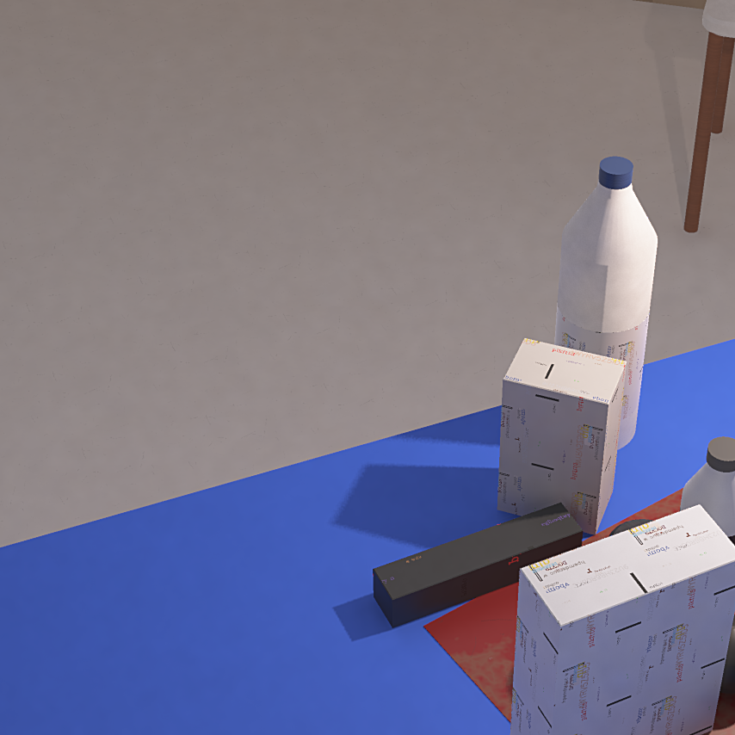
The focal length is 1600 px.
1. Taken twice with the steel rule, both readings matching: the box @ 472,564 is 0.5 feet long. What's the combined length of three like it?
1.5 feet
